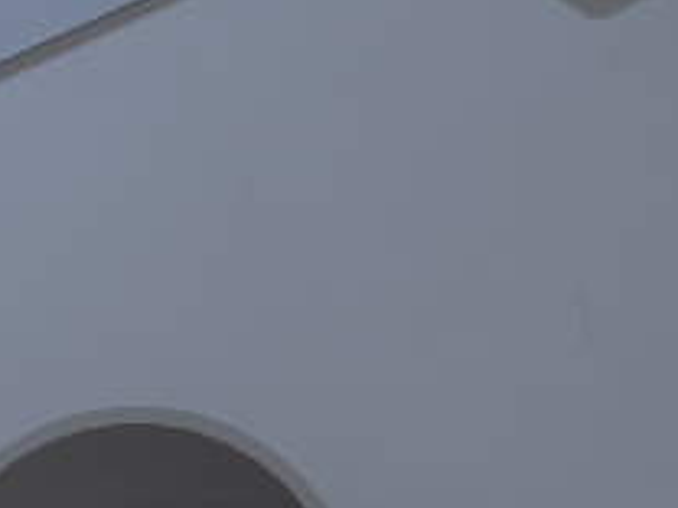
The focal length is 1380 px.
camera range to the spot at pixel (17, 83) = 38 cm
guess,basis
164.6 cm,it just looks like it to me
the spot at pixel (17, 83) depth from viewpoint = 38 cm
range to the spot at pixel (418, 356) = 35.3 cm
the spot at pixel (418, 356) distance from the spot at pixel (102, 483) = 10.3 cm
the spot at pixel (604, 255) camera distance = 36.1 cm
